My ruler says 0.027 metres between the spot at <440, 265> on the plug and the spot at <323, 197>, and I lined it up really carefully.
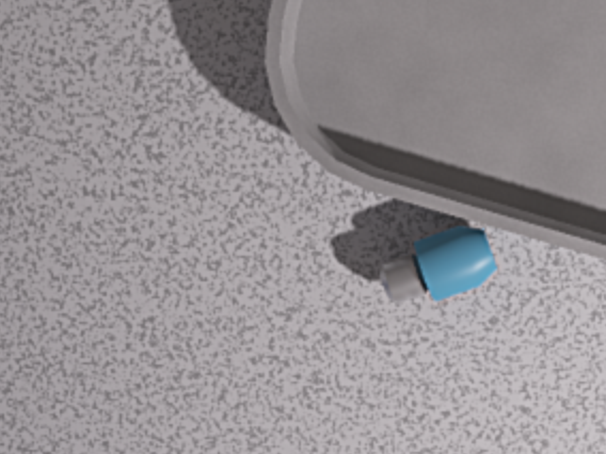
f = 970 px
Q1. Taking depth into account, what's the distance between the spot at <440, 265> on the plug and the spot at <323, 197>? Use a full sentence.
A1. The vector from the spot at <440, 265> on the plug to the spot at <323, 197> has a length of 0.027 metres.

